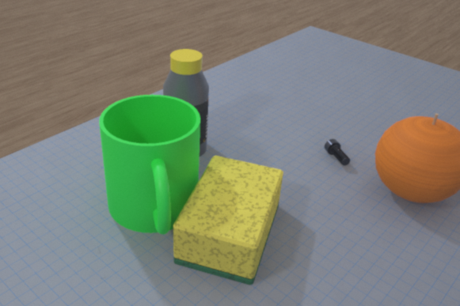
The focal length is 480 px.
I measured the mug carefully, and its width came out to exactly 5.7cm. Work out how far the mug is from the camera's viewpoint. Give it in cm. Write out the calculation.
True span ≈ 5.7 cm, as given
Opposite edges: (104, 164), (198, 164)
Span in the image = 198 - 104 = 94 px
Distance from the camera = focal length · true span / span in the image = 480 · 5.7 / 94 = 29.1 cm
